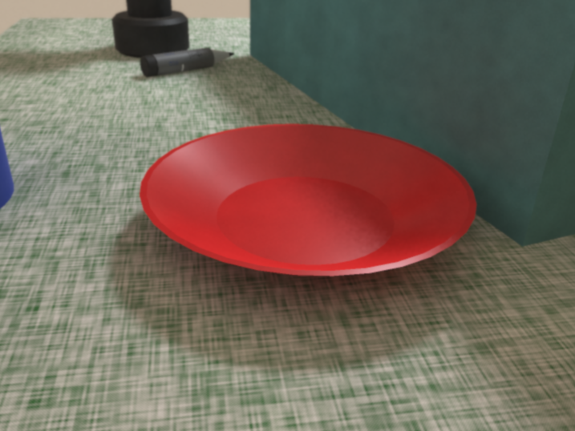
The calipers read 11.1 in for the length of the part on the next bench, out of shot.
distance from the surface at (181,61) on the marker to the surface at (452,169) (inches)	11.6
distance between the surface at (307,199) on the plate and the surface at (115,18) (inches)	14
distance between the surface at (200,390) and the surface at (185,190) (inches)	4.6
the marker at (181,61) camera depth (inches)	19
